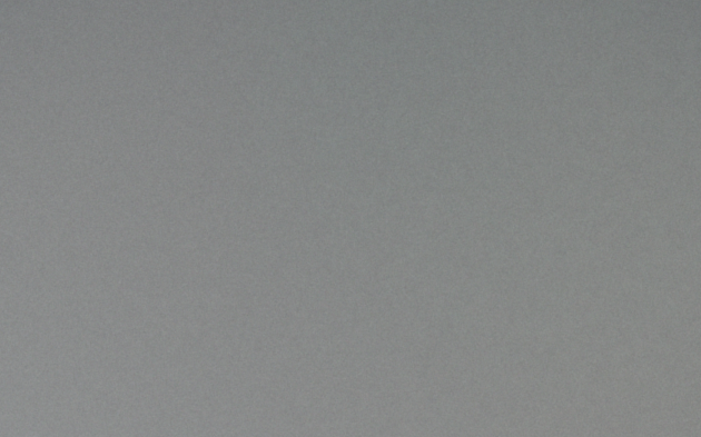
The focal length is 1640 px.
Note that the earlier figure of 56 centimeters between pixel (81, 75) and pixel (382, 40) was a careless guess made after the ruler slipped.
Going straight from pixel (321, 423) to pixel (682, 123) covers 8.3 centimeters.
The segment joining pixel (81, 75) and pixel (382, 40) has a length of 5.3 centimeters.
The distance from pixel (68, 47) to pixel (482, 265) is 8.7 centimeters.
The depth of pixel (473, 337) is 25.3 centimeters.
